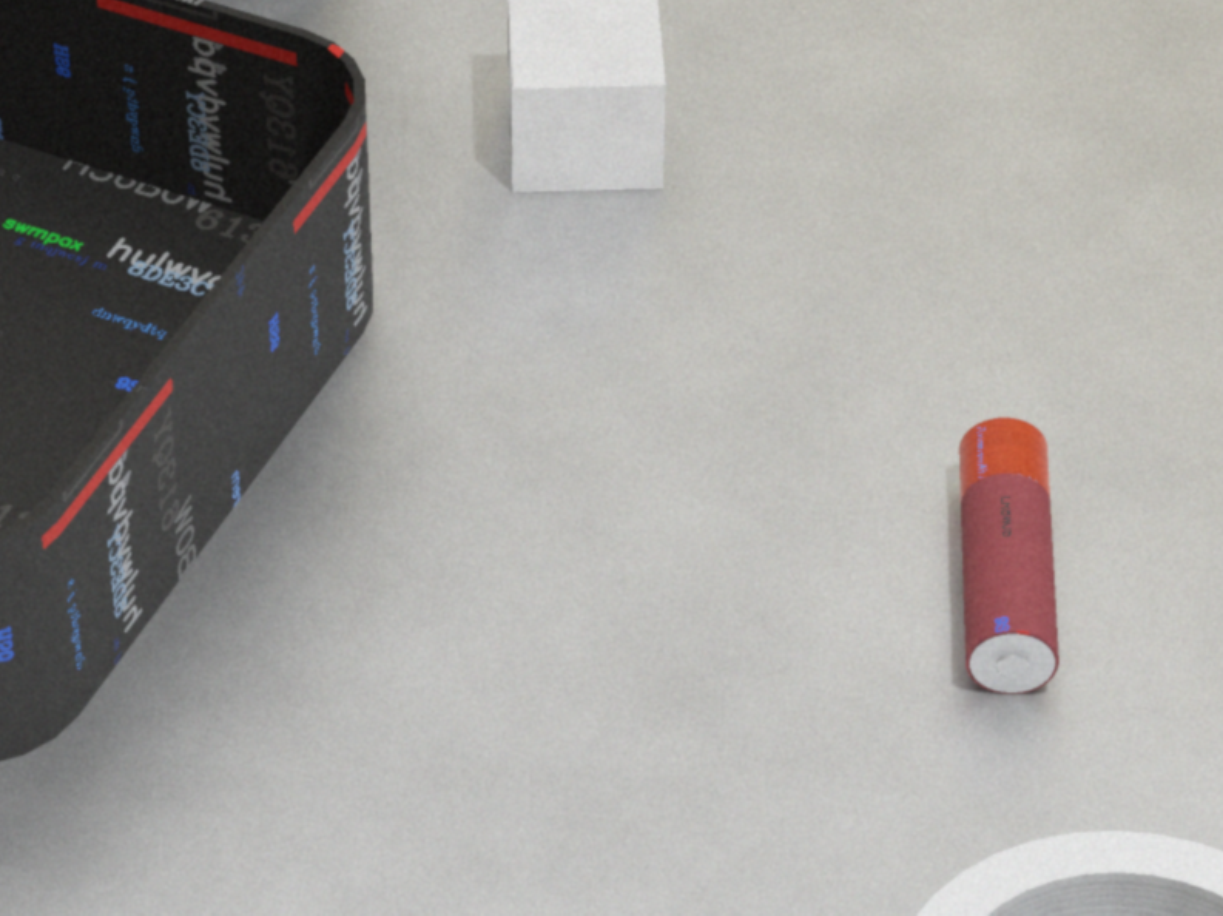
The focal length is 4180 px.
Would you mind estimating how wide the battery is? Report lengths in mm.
roughly 20 millimetres

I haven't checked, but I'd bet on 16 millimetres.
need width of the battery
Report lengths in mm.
roughly 20 millimetres

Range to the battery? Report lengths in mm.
roughly 951 millimetres

